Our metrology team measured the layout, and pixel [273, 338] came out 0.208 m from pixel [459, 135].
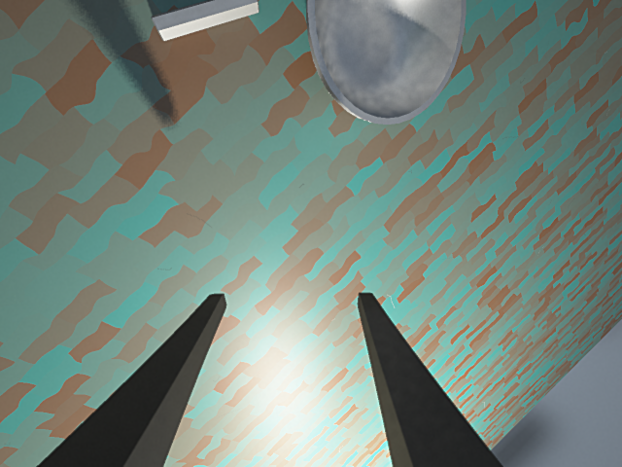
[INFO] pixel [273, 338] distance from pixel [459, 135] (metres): 0.208
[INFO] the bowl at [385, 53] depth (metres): 0.13
